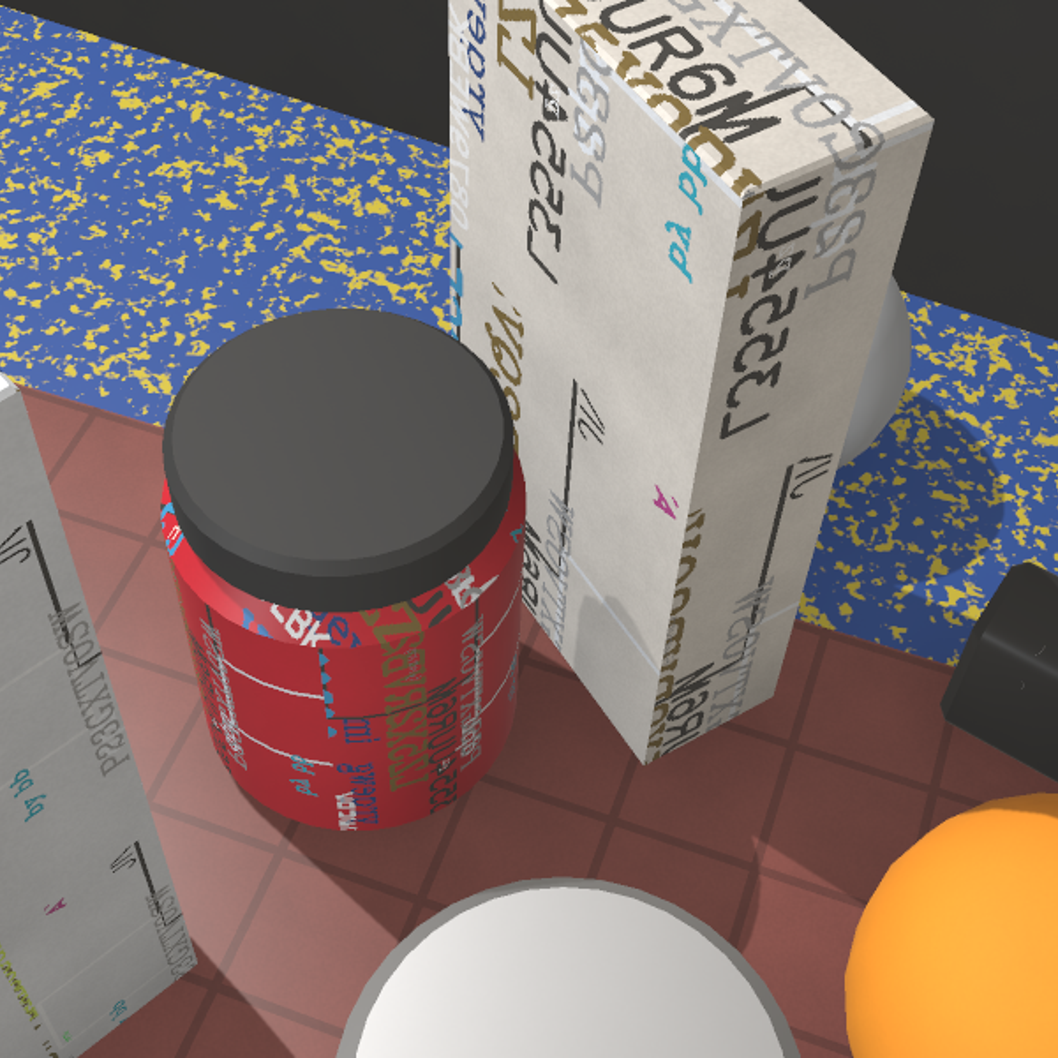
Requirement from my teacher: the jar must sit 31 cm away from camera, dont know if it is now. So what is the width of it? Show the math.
Distance ≈ 31.7 cm
Opposite edges: (171, 569), (522, 569)
Apparent span = 522 − 171 = 351 px
Focal length ≈ 1700 px
True span = distance × apparent span / focal length = 31.7 × 351 / 1700 = 6.5 cm
